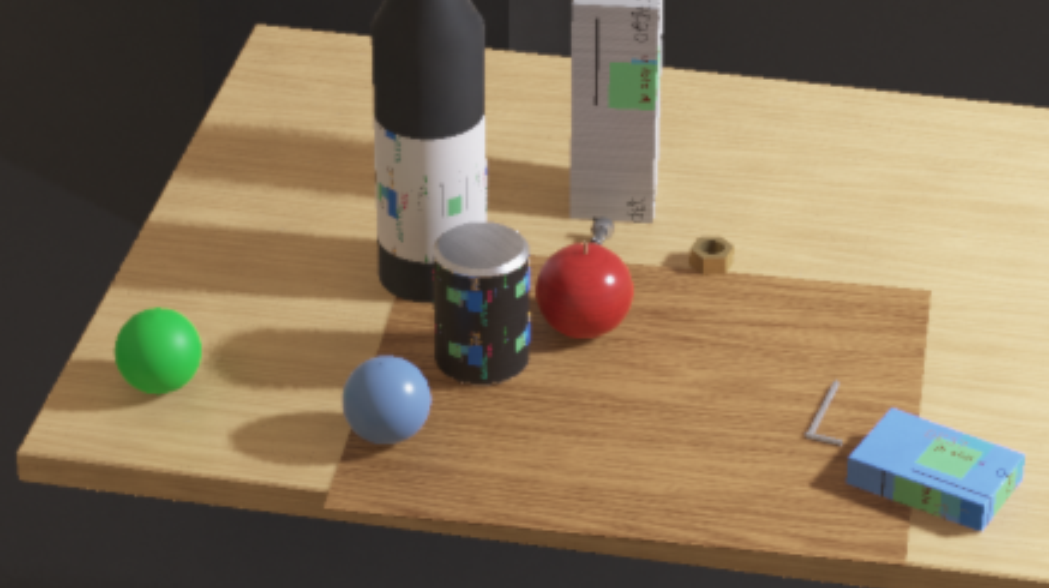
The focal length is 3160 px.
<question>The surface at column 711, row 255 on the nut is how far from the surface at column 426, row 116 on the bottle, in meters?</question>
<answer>0.28 metres</answer>
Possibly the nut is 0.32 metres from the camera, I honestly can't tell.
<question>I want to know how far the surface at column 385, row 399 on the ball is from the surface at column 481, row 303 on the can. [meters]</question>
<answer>0.11 metres</answer>
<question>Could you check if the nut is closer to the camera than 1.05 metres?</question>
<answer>No</answer>
